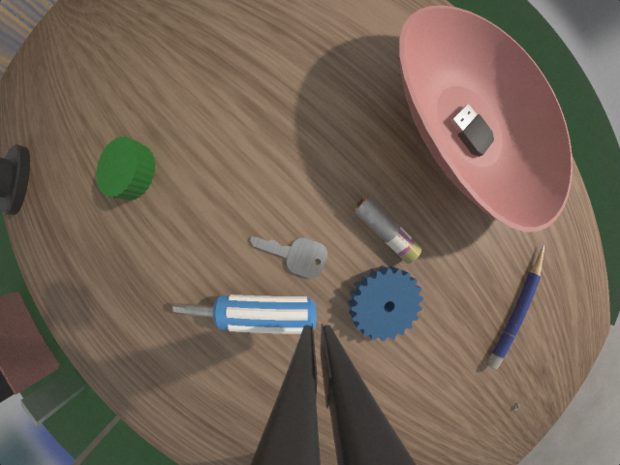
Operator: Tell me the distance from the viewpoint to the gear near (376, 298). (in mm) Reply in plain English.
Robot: In camera coordinates, the gear near (376, 298) has a depth of 141 mm.
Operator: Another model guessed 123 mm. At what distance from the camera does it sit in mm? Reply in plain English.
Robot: Relative to the camera, the gear near (376, 298) sits at a depth of 141 mm.
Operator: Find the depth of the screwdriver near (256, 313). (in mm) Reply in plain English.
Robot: The camera depth at the screwdriver near (256, 313) is 129 mm.
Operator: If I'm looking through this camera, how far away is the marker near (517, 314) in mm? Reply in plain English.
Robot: Seen from the camera, the marker near (517, 314) lies at a depth of 151 mm.
